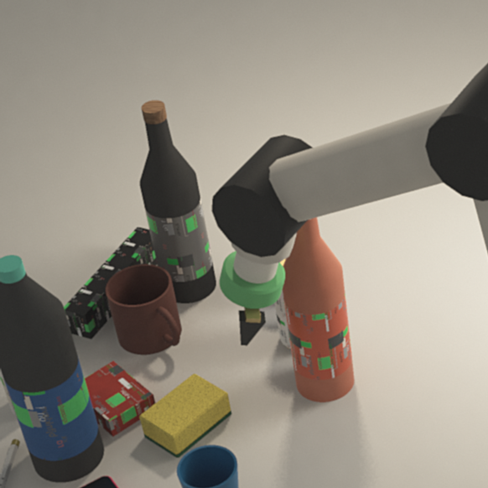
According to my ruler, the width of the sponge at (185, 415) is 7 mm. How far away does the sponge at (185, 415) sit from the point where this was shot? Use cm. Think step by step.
7 mm can't be right, so I'll go by the picture.
True span ~ 7.1 cm
Edges: (168, 393), (203, 436)
Span in pixels = sqrt((203 - 168)**2 + (436 - 393)**2) = 55 px
Focal length ~ 1370 px
Depth = focal length * true span / span in pixels = 1370 * 7.1 / 55 = 176.9 cm
